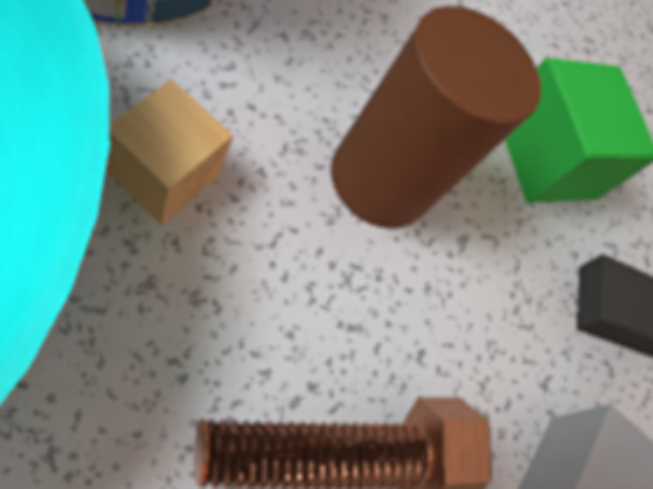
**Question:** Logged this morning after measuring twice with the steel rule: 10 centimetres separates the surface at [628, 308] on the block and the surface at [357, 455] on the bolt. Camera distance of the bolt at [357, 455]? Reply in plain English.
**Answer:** It's 13.2 centimetres away.

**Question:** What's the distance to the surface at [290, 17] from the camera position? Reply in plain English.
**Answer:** It's 19.5 centimetres away.

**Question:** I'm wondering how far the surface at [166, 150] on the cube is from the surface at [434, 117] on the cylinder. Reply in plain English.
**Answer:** 6 centimetres

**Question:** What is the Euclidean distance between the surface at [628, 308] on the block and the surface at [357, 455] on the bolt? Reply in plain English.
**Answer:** 10 centimetres, going by the figure you gave.

